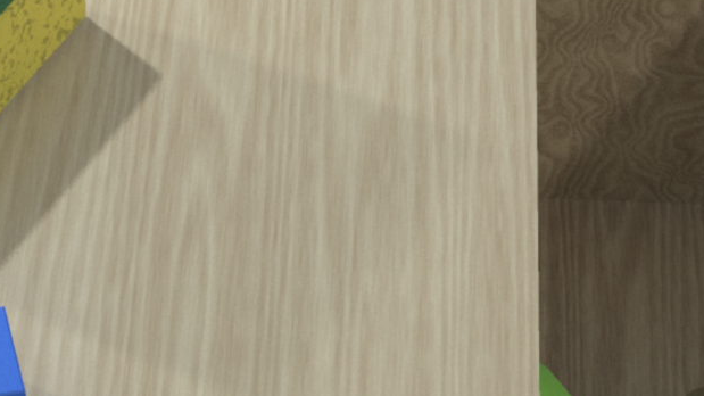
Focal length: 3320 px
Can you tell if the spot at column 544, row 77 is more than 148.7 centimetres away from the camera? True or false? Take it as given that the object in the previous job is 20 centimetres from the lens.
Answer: false
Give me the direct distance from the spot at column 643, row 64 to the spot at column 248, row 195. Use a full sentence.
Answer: The 3D distance between the spot at column 643, row 64 and the spot at column 248, row 195 comes to 23.9 centimetres.
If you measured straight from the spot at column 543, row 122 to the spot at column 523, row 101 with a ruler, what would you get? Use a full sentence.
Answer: The 3D distance between the spot at column 543, row 122 and the spot at column 523, row 101 comes to 18.7 centimetres.
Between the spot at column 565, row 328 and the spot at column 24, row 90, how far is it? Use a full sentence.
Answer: Measured in 3D, the distance from the spot at column 24, row 90 to the spot at column 565, row 328 is 24.3 centimetres.
